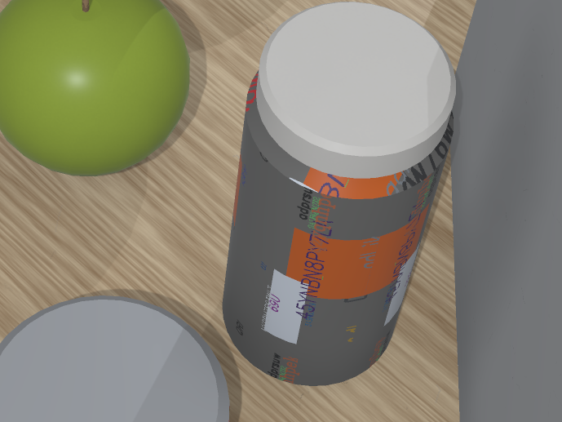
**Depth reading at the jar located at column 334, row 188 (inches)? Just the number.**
18.3

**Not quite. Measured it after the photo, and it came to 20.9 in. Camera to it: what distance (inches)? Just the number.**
20.9

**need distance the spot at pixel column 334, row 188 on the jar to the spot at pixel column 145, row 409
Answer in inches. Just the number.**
4.9

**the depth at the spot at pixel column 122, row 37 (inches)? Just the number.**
25.3

